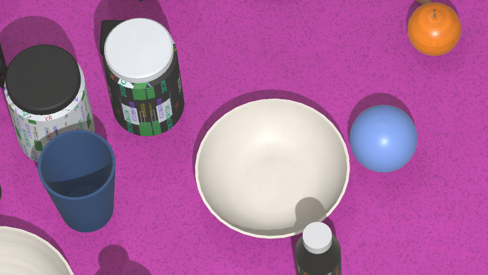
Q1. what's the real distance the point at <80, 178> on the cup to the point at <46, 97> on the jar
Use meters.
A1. 0.12

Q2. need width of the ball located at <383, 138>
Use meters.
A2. 0.07

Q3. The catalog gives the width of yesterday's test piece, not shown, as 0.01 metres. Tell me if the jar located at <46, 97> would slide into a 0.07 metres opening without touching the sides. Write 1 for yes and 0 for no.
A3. 0

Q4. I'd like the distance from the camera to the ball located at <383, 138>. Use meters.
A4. 2.68

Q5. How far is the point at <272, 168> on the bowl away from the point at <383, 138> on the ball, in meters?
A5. 0.14

